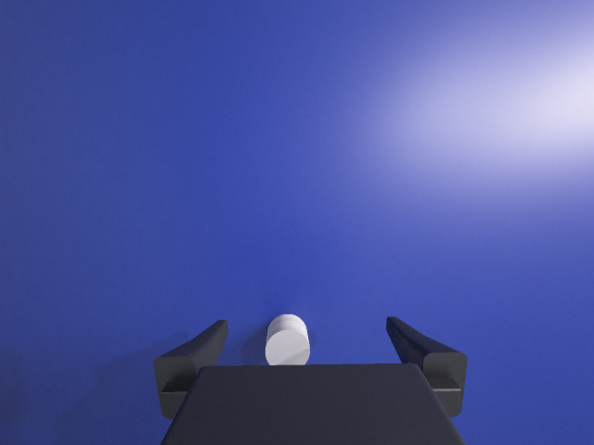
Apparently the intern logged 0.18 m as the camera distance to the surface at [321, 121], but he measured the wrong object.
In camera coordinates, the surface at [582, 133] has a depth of 0.195 m.
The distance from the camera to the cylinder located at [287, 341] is 0.169 m.
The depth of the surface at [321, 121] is 0.183 m.
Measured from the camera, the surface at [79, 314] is 0.183 m away.
